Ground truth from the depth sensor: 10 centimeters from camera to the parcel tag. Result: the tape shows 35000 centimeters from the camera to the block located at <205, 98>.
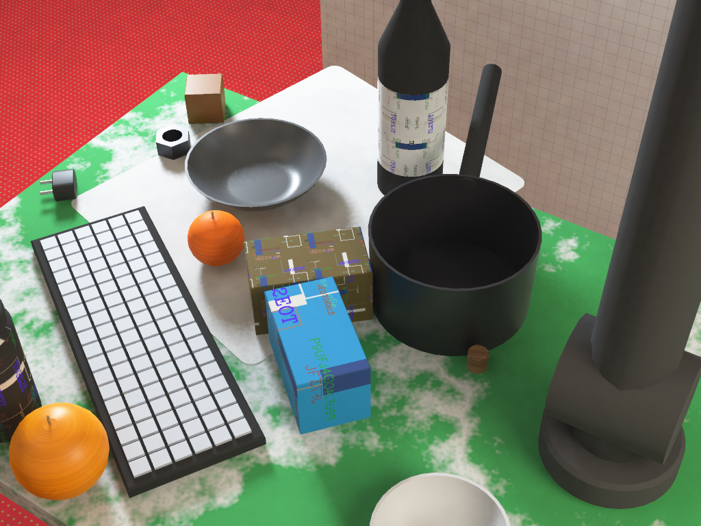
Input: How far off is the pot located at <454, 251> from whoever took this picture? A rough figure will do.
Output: I'd say 113 centimeters.
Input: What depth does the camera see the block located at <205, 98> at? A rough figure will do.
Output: Roughly 128 centimeters. The 35000 centimeters figure must have the wrong number or unit.
